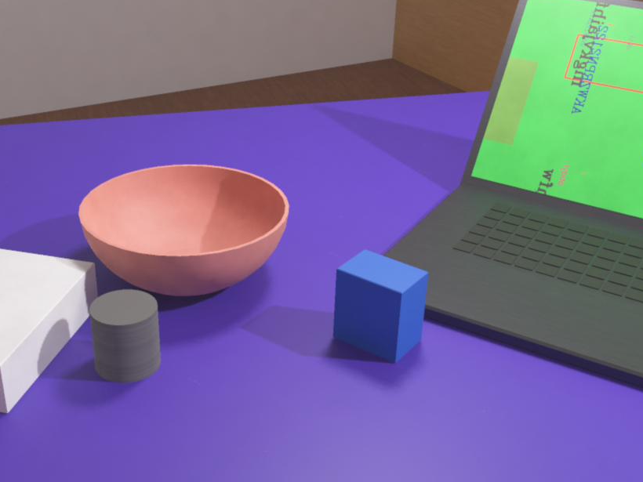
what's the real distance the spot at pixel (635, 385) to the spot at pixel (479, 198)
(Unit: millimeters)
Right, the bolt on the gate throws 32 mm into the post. approx 295 mm
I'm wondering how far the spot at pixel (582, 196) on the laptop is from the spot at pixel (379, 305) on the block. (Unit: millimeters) Around 322 mm.
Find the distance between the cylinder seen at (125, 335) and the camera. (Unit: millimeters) It's 617 mm away.
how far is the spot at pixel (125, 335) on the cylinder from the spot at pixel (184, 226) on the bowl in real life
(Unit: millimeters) roughly 215 mm
